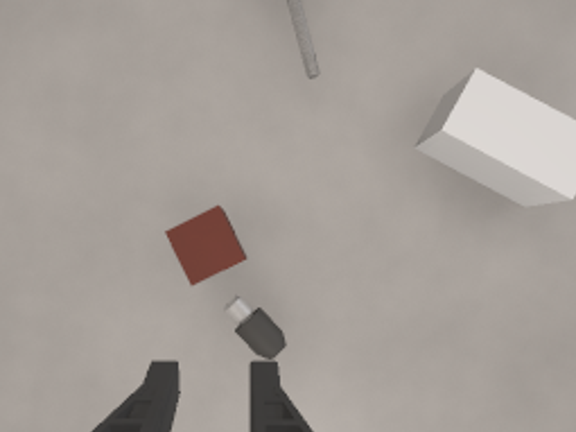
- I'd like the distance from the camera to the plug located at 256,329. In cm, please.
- 24cm, roughly.
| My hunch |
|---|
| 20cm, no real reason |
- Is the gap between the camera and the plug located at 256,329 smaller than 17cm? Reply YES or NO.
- NO.
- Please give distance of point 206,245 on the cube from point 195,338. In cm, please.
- Estimated: 6cm.
